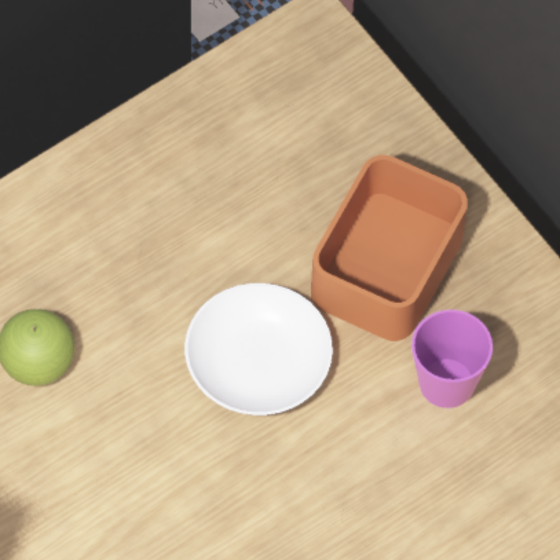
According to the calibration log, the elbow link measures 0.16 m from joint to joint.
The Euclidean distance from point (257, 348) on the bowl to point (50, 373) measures 0.23 m.
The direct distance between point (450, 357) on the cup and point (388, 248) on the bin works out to 0.15 m.
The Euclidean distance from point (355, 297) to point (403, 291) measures 0.09 m.
